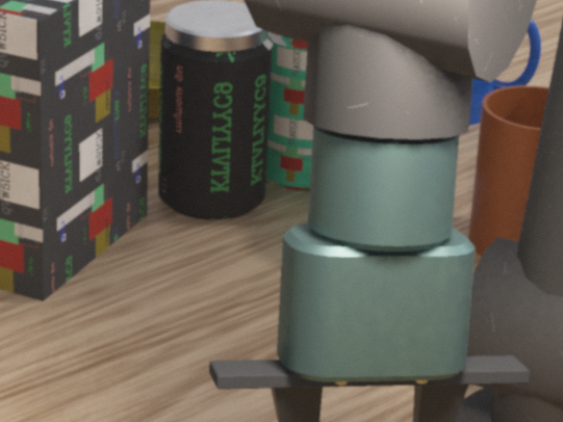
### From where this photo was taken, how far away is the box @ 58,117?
113.2 cm, roughly.

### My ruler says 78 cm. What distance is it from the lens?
That's 78 cm.

